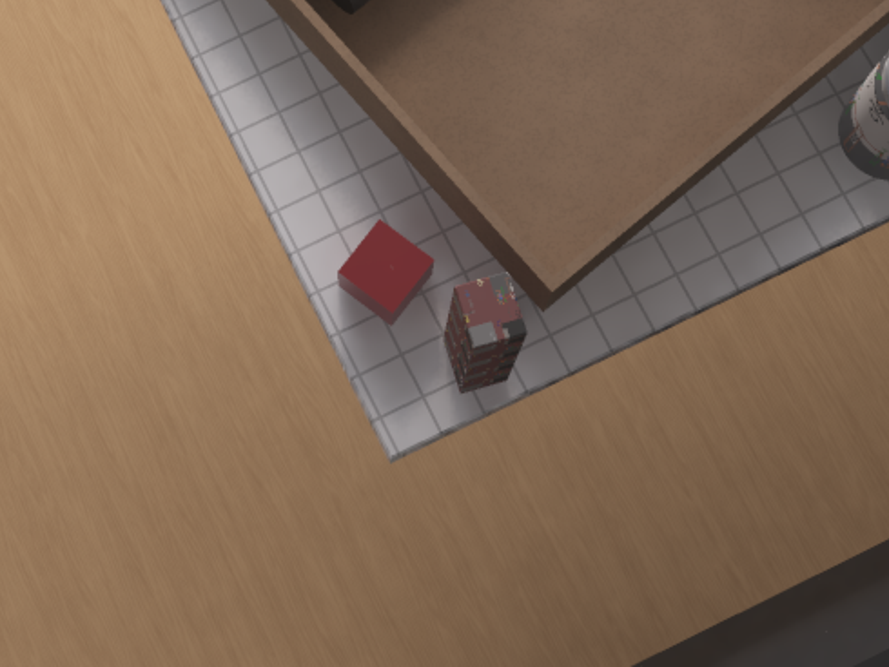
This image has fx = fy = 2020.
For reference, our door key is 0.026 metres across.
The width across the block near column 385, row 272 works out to 0.05 metres.
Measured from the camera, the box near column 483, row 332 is 1.32 metres away.
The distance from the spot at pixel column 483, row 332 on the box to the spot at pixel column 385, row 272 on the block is 0.17 metres.
